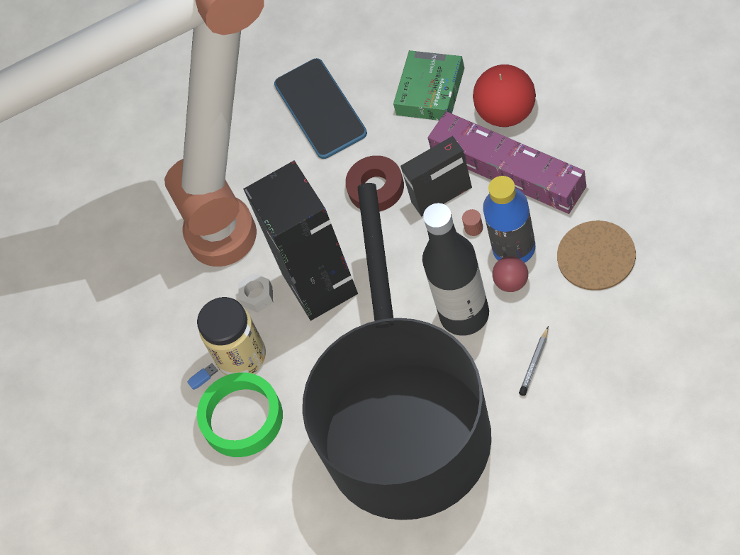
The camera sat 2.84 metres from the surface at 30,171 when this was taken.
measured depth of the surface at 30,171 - 2.84 metres
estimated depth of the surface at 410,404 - 2.51 metres
